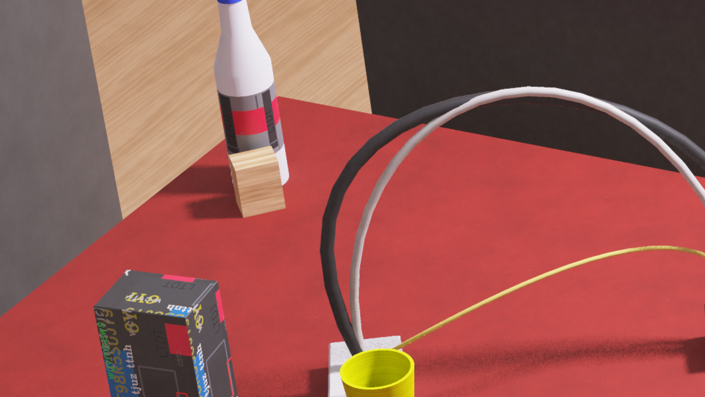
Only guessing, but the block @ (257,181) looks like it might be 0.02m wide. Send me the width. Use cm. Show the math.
Depth ≈ 320.8 cm
Edge pixels: (233, 185), (280, 177)
Apparent span = √((280 - 233)² + (185 - 177)²) = 48 px
Focal length ≈ 3110 px
Actual span = depth × apparent span / focal length = 320.8 × 48 / 3110 = 5.0 cm
